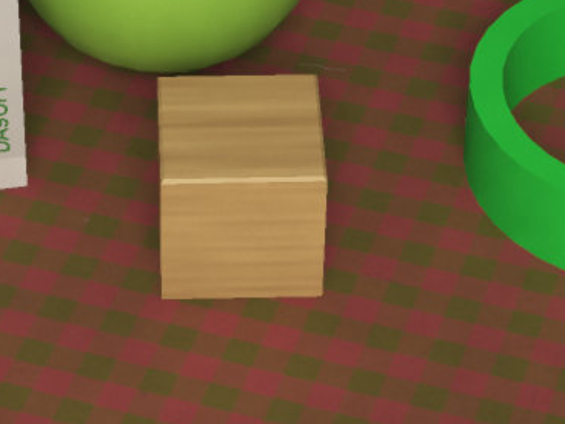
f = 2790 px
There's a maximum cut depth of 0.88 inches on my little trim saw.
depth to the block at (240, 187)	25 inches
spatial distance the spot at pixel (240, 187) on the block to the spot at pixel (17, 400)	3 inches
